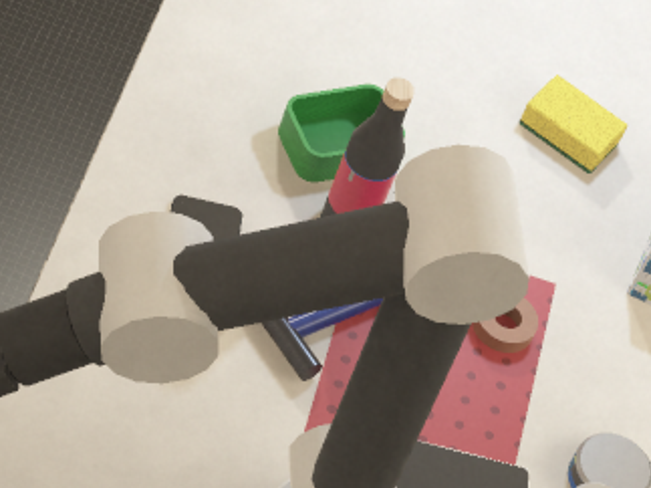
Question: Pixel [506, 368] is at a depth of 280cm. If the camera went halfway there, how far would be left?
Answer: 140cm

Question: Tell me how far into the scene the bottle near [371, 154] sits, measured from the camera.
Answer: about 274cm

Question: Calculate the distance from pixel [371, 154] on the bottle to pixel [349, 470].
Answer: about 44cm

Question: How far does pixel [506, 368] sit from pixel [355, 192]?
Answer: about 25cm

